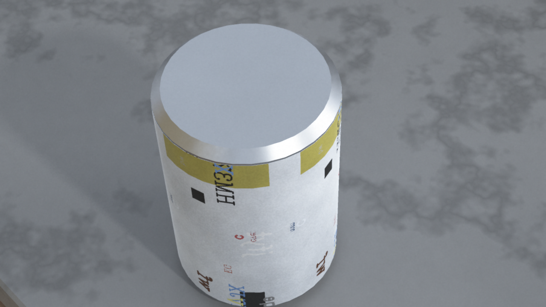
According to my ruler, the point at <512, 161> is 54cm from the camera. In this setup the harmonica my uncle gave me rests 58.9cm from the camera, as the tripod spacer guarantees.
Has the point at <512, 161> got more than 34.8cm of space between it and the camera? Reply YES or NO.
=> YES.
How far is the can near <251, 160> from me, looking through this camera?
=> 39.5cm.
